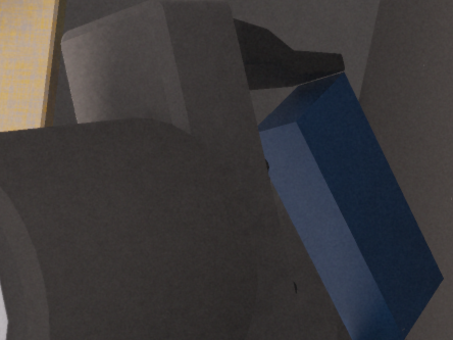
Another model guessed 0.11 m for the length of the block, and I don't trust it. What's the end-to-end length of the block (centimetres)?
8.3 cm.
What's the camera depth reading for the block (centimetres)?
40.7 cm.
